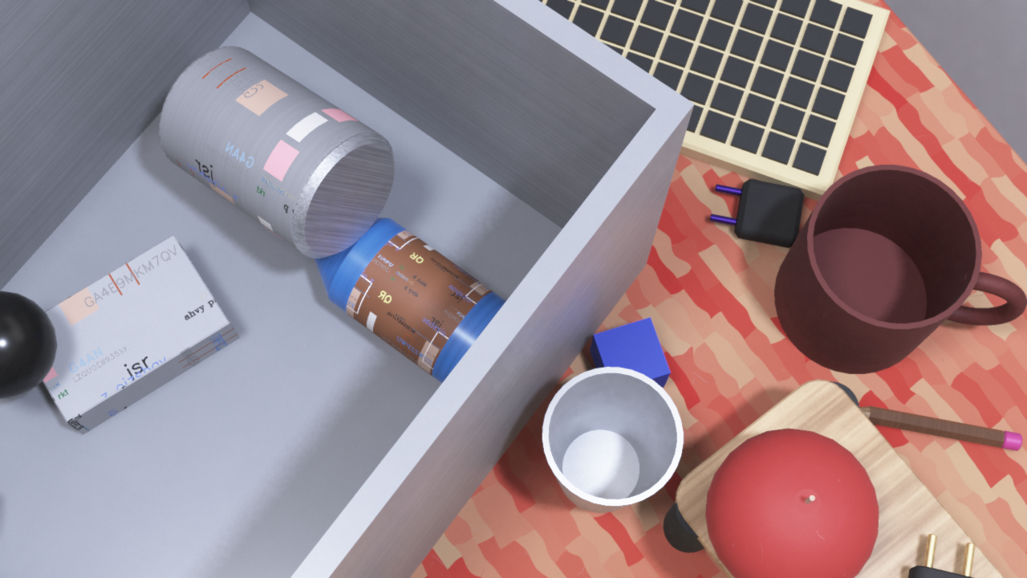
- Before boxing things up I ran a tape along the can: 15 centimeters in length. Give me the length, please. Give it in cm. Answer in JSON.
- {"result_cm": 15}
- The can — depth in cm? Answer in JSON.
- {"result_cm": 84.2}
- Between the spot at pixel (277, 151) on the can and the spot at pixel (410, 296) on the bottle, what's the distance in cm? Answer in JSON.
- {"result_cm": 12.6}
